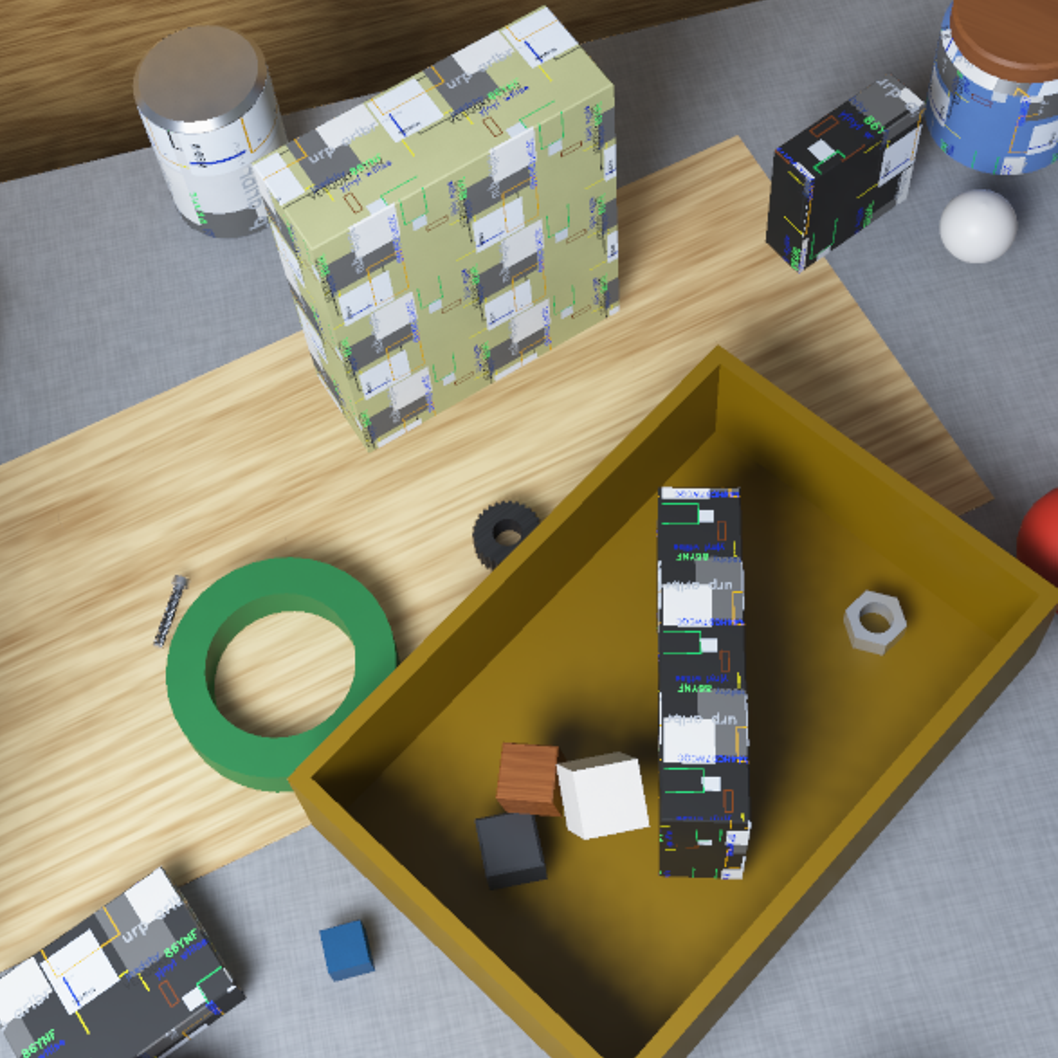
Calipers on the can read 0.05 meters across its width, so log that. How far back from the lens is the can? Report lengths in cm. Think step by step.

Physical size = 5.0 cm, as given
Edge pixels: (156, 152), (278, 111)
Size in the image = sqrt((278 - 156)**2 + (152 - 111)**2) = 129 px
Focal length ~ 1880 px
Distance from the camera = focal length * physical size / size in the image = 1880 * 5.0 / 129 = 72.9 cm
